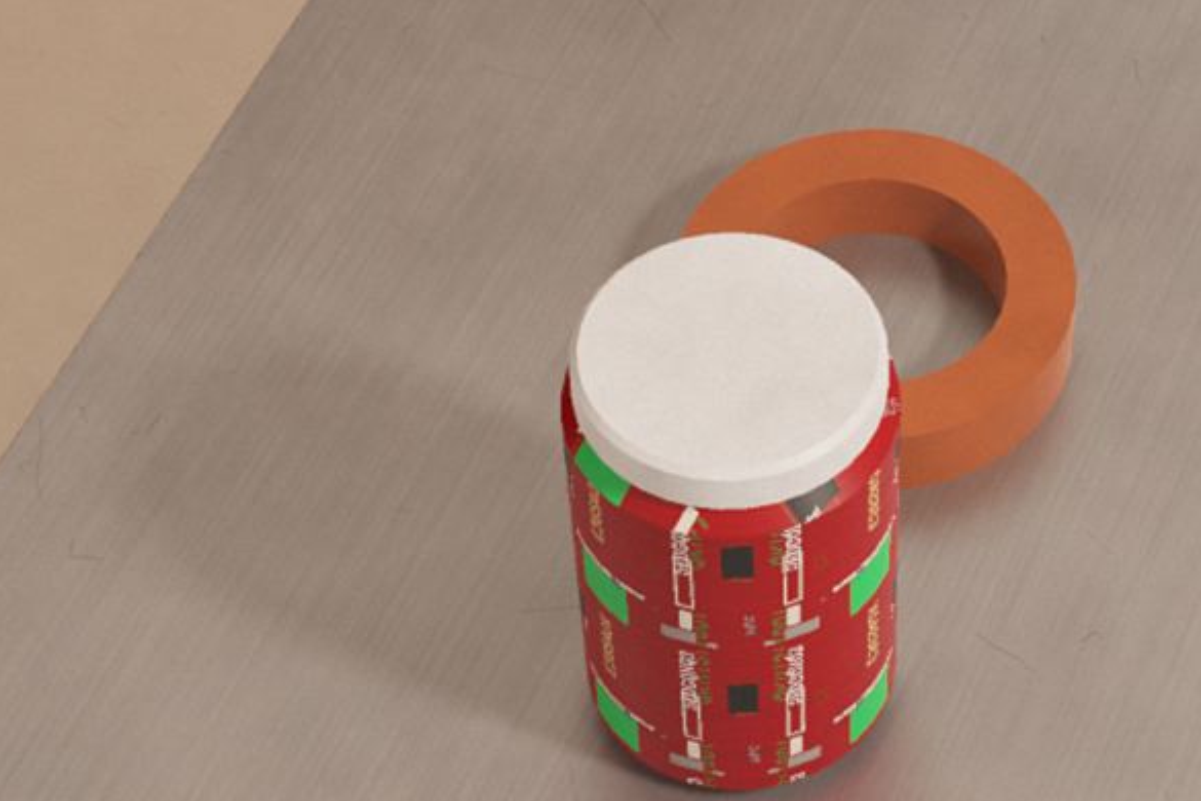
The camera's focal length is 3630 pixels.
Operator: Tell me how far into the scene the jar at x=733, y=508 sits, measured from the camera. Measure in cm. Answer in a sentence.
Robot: The depth of the jar at x=733, y=508 is 86 cm.
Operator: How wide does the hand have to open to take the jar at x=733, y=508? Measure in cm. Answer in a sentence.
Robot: In reality, the jar at x=733, y=508 is 8 cm wide.
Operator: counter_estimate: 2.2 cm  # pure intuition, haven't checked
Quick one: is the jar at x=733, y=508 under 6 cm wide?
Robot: no
